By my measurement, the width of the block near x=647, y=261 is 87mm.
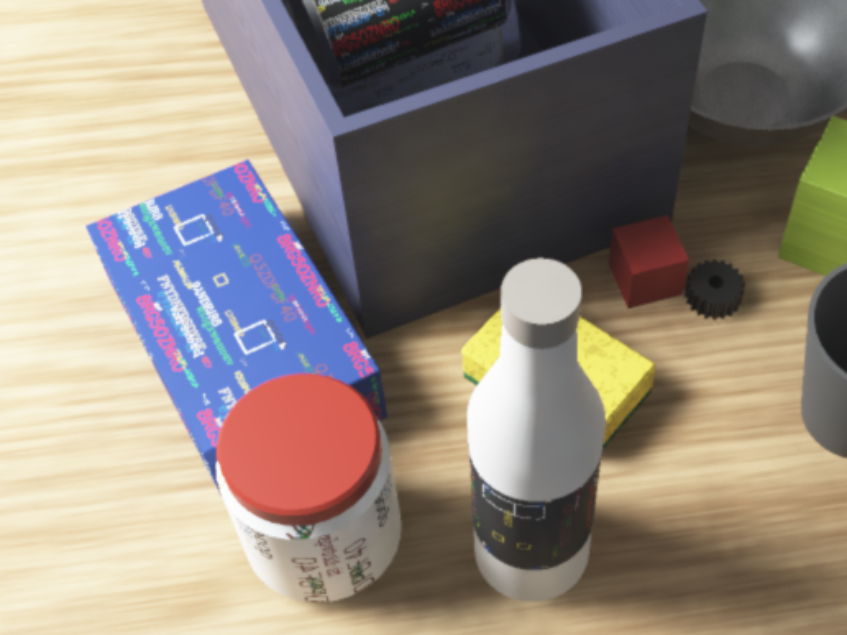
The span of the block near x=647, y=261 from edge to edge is 87mm.
